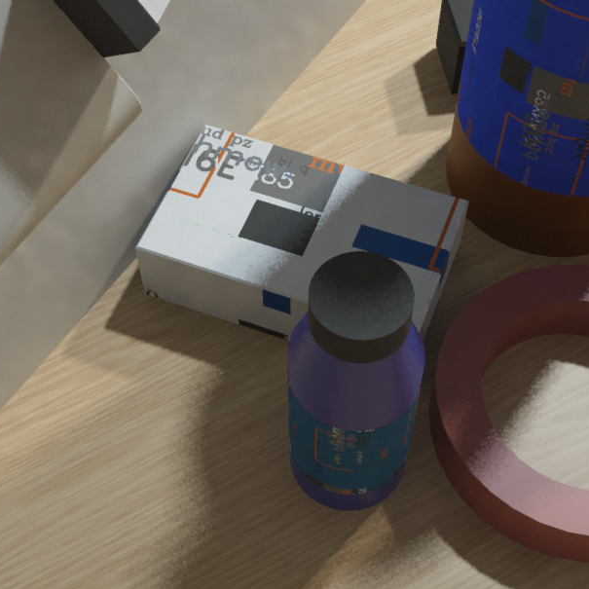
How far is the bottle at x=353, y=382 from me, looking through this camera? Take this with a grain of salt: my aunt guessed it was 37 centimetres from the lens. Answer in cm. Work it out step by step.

Real size ~ 4.0 cm
Opposite edges: (288, 381), (421, 381)
Apparent size = 421 - 288 = 133 px
Focal length ~ 1100 px
Depth = focal length * real size / apparent size = 1100 * 4.0 / 133 = 33.1 cm
